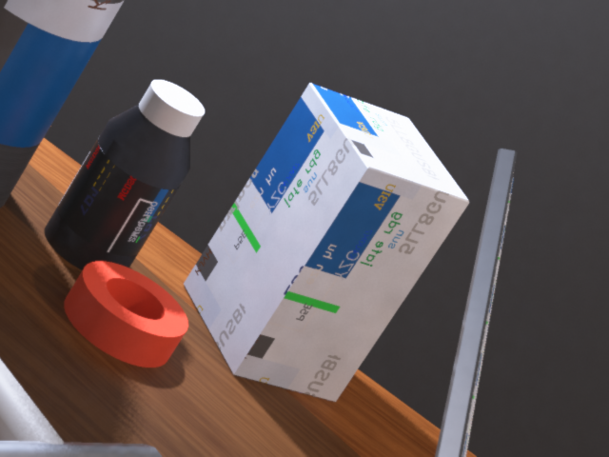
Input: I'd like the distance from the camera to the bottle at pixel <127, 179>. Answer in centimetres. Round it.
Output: 120
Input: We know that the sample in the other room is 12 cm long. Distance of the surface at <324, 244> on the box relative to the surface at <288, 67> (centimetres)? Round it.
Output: 37
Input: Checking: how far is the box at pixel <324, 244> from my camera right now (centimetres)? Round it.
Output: 119
